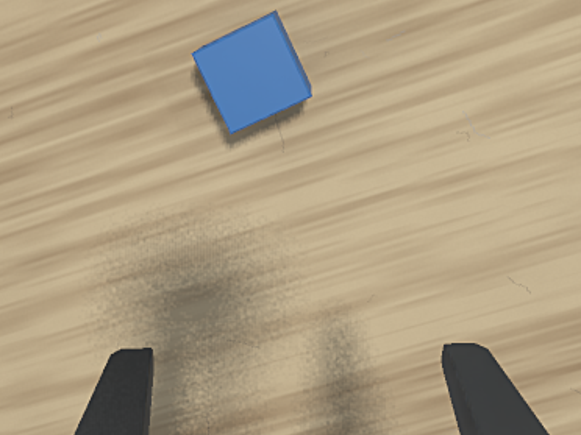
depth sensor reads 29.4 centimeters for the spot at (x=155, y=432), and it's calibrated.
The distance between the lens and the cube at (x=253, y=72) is 23 centimeters.
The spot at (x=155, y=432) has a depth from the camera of 29.4 centimeters.
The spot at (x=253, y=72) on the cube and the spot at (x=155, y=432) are 14.1 centimeters apart.
